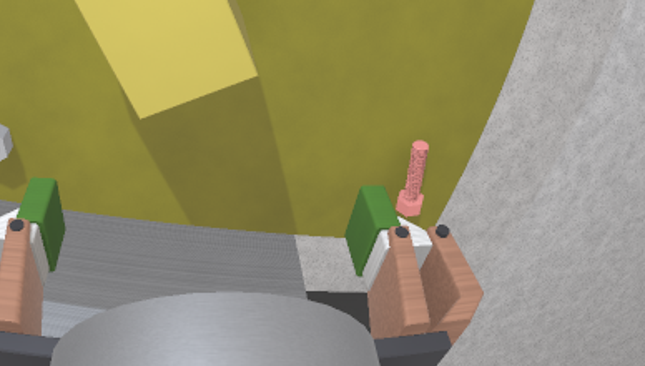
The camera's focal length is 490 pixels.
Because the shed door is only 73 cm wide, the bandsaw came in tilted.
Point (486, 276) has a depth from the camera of 204 cm.
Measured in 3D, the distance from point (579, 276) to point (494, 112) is 133 cm.
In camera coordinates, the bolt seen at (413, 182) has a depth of 36 cm.
